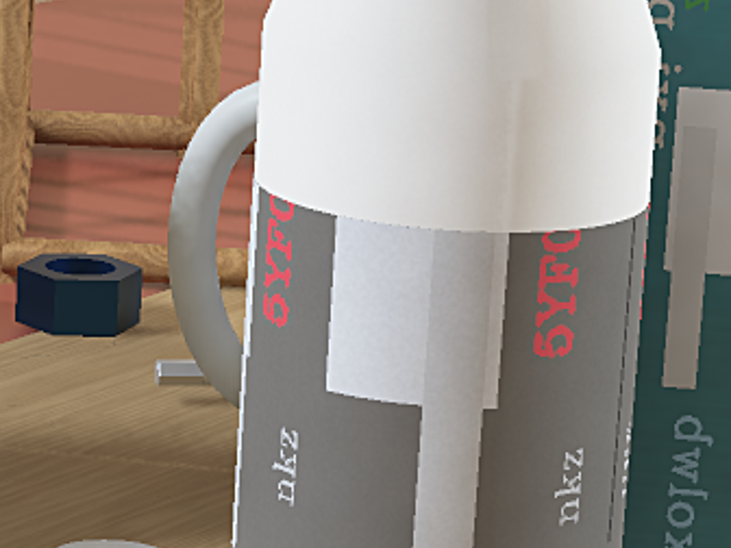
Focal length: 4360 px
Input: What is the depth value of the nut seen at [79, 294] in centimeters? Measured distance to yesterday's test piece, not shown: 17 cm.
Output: about 101 cm
